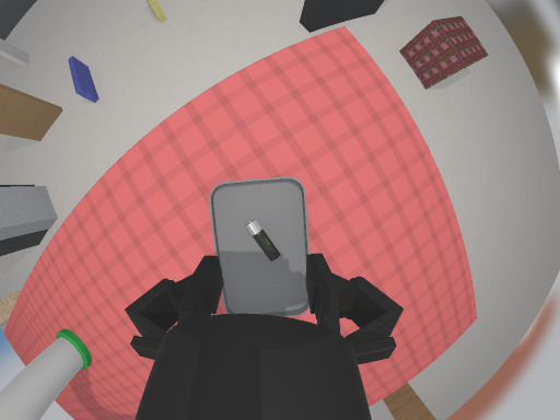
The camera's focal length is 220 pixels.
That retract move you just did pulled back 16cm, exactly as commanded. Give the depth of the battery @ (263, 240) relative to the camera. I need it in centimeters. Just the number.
24.1
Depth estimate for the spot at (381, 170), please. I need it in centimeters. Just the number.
26.4
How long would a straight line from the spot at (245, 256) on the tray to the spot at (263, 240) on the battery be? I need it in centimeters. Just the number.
3.4
